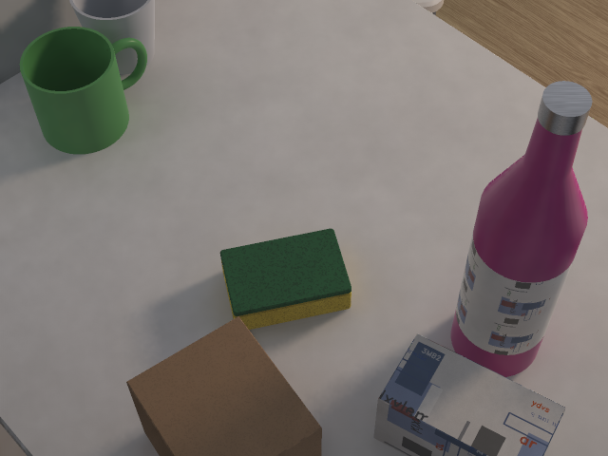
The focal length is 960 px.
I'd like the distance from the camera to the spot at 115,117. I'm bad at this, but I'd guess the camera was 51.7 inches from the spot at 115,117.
37.4 inches

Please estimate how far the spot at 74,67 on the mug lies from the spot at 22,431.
15 inches

